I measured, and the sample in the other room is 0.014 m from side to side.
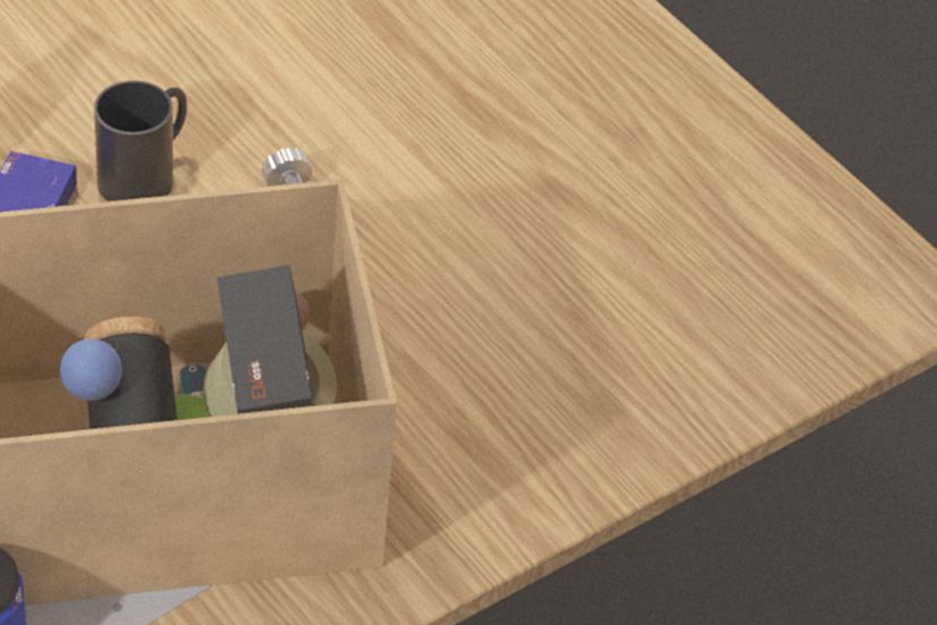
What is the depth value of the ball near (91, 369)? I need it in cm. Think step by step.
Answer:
True span ≈ 5.1 cm
Endpoints: (60, 369), (121, 369)
Apparent span = 121 − 60 = 61 px
Focal length ≈ 2700 px
Depth = focal length × true span ÷ apparent span = 2700 × 5.1 ÷ 61 = 225.7 cm
